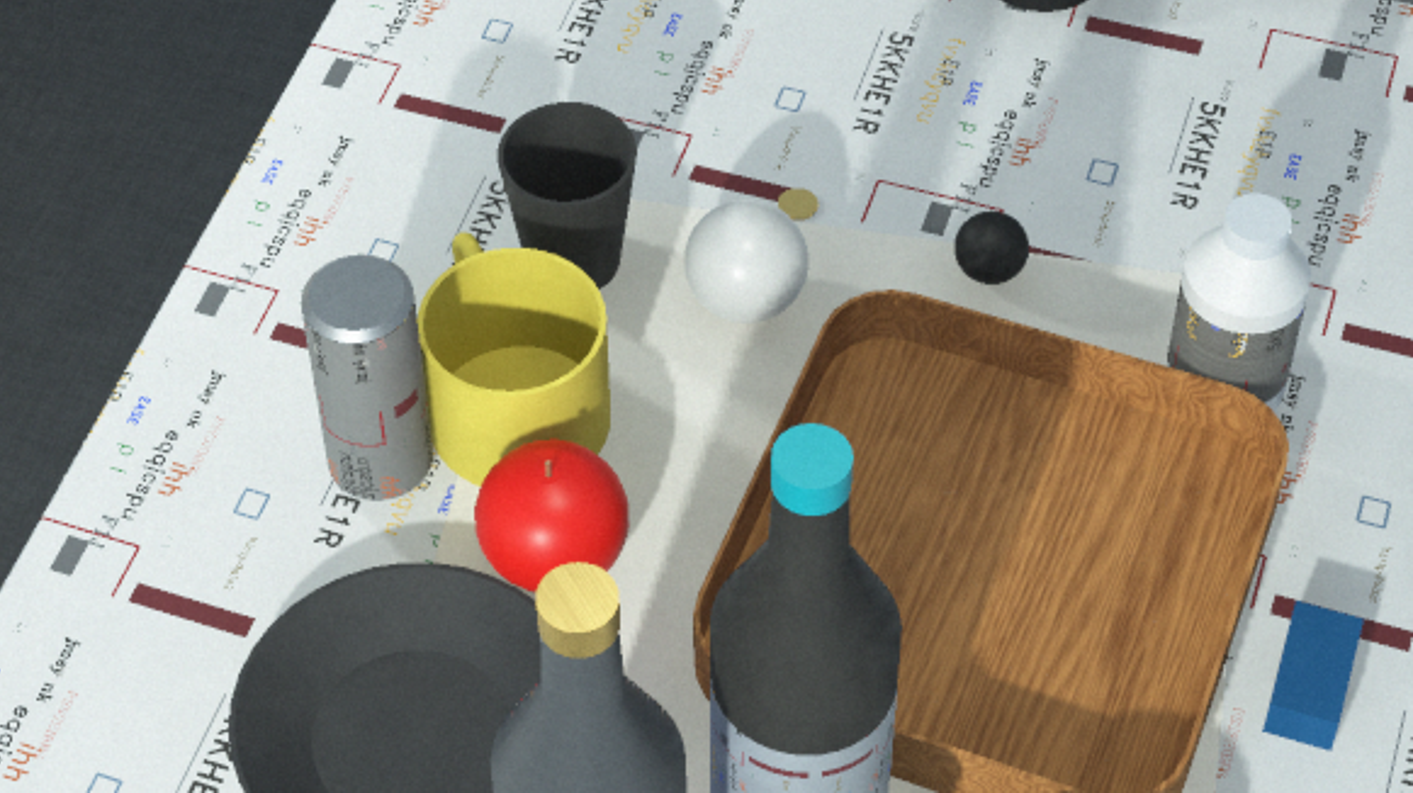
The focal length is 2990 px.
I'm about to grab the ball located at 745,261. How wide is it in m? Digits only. 0.06
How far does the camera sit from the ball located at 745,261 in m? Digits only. 1.49
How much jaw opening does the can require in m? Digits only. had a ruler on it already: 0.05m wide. 0.05
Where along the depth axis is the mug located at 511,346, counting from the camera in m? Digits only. 1.48
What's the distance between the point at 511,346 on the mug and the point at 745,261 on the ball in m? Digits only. 0.13
